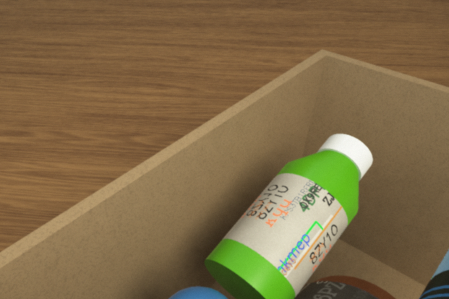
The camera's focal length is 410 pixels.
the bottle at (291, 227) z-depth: 206 millimeters
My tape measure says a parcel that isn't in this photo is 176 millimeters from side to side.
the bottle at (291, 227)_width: 47 millimeters
